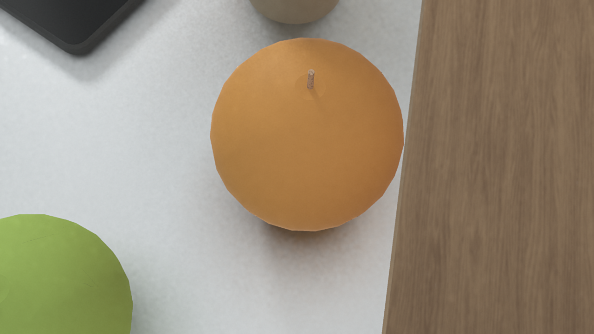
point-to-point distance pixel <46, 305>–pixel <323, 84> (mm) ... 129
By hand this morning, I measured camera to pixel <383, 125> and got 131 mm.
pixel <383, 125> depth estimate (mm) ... 131
